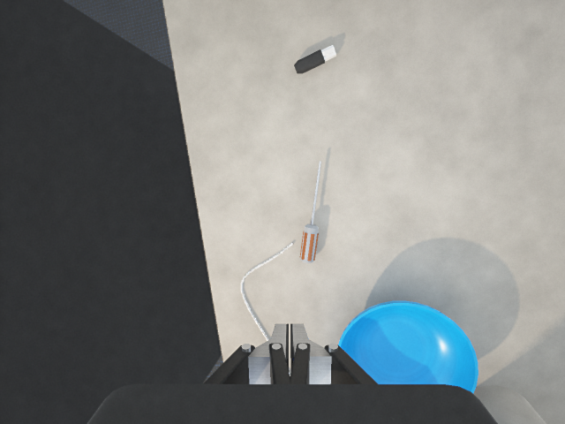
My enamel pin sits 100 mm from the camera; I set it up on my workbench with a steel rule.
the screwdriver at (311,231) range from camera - 379 mm.
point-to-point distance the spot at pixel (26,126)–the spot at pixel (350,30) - 587 mm.
